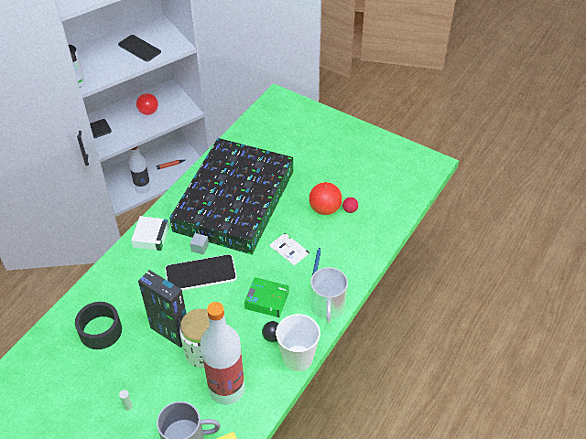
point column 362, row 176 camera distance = 2.04 meters.
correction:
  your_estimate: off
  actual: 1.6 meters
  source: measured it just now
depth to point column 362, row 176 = 1.6 meters.
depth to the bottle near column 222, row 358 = 1.16 meters.
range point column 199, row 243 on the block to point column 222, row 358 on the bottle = 0.34 meters.
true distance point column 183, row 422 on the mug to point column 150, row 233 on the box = 0.38 meters.
